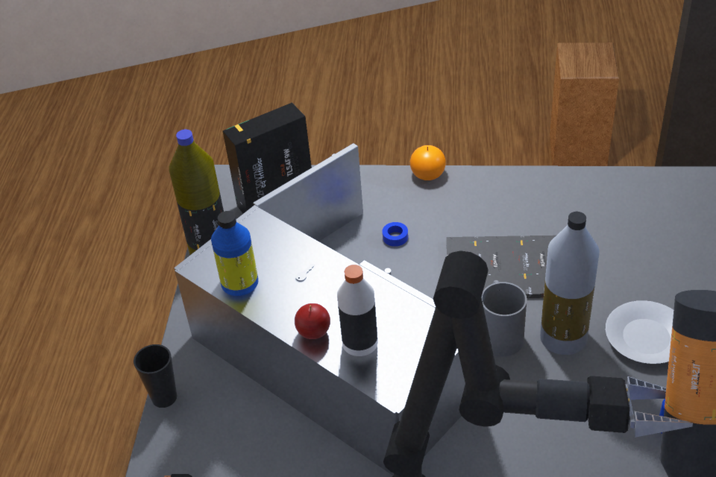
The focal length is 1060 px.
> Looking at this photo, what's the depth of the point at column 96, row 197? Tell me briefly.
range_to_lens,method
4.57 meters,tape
From what you told me, 4.57 meters.
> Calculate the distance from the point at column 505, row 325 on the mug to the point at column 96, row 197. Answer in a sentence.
I get 2.64 meters.
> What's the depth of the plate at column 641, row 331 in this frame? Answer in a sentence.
The camera is 2.51 meters from the plate at column 641, row 331.
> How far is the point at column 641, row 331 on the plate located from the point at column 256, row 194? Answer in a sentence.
It comes to 1.05 meters.
